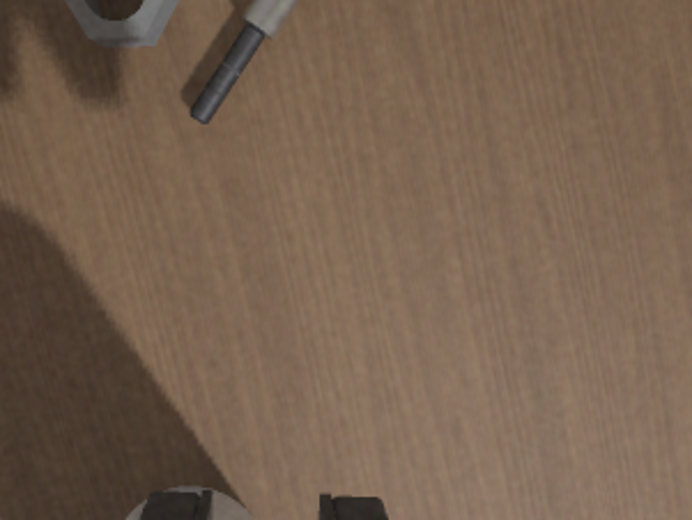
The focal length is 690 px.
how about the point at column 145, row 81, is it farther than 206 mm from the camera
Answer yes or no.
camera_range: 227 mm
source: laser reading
yes
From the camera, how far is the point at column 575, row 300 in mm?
246 mm
